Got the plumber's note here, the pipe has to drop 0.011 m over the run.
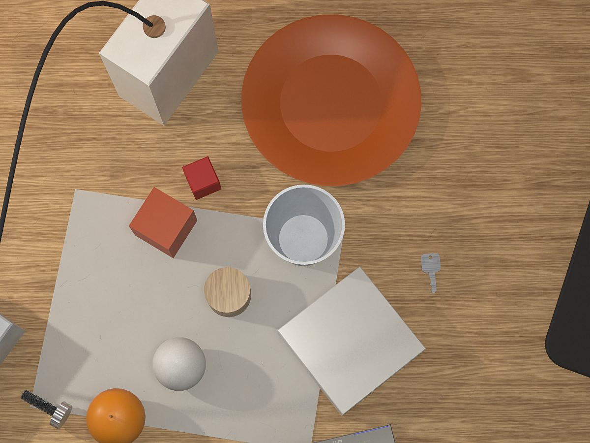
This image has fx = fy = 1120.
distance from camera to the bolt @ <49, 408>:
1.192 m
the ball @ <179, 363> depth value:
1.165 m
